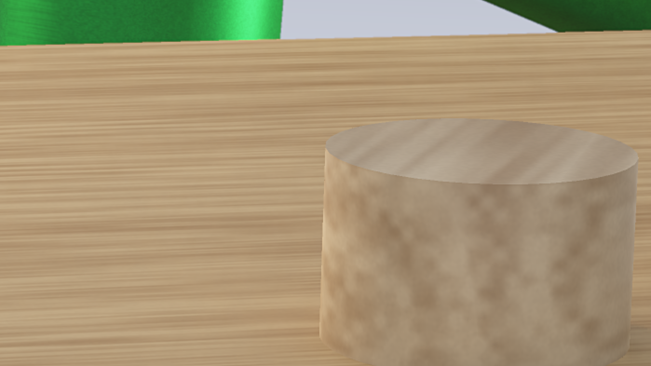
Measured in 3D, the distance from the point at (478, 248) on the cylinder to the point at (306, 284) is 59 mm.
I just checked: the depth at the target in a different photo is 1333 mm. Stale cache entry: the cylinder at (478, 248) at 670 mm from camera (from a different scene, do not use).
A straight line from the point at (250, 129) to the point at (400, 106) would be 35 mm long.
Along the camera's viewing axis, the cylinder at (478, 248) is 625 mm out.
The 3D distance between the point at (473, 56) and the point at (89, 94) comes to 83 mm.
